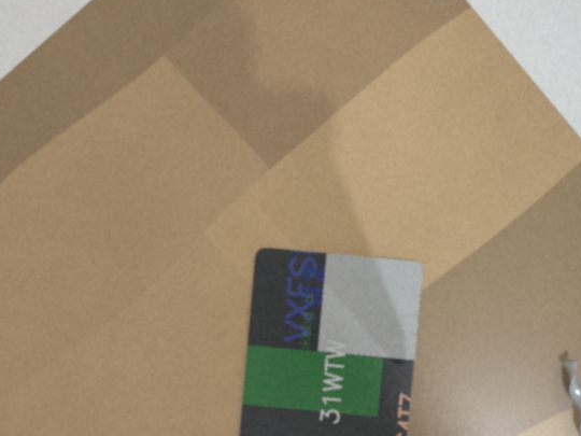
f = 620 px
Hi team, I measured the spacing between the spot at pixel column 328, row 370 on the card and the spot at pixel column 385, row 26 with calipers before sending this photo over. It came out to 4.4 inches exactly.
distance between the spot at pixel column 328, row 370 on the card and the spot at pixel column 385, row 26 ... 4.4 inches
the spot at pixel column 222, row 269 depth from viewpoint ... 7.9 inches
